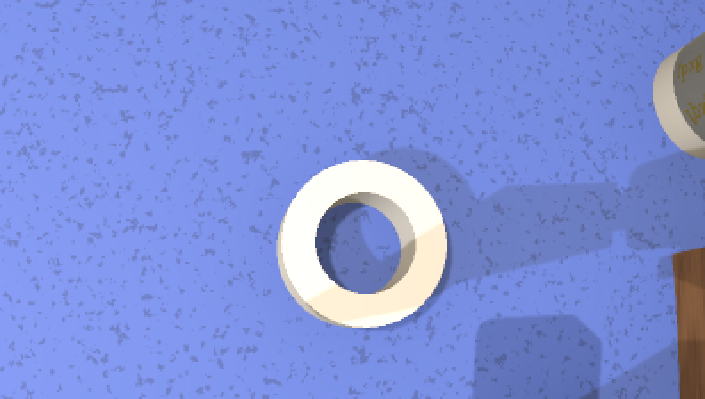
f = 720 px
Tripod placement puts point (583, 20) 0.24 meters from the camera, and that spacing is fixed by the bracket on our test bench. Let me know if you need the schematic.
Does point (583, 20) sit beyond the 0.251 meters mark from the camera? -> No.
